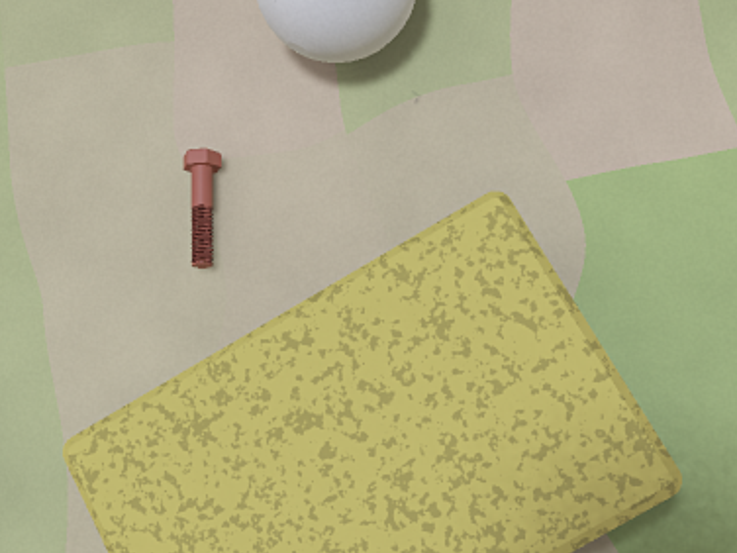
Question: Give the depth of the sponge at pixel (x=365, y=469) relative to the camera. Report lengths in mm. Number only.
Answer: 196

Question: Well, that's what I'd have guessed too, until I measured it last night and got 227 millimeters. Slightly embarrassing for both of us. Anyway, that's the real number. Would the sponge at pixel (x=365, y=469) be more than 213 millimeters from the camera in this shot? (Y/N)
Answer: Y

